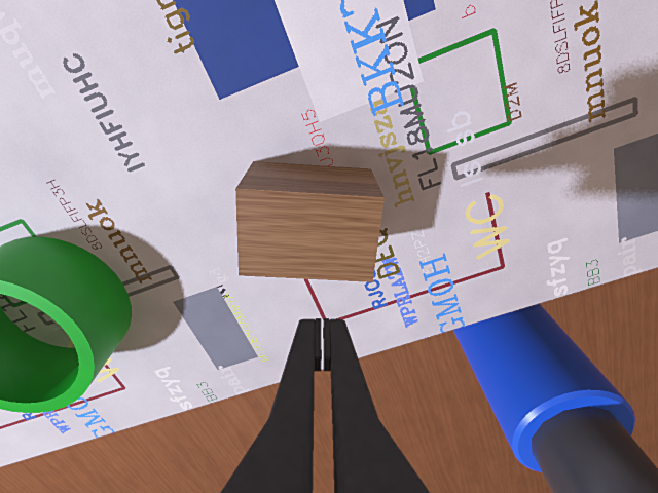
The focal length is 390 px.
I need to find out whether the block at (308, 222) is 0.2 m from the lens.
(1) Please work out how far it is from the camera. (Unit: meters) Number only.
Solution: 0.18
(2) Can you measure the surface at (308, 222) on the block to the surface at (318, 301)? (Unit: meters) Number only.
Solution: 0.092
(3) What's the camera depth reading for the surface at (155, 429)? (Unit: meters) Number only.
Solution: 1.199
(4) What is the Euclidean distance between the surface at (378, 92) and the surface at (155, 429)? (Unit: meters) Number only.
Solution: 1.307
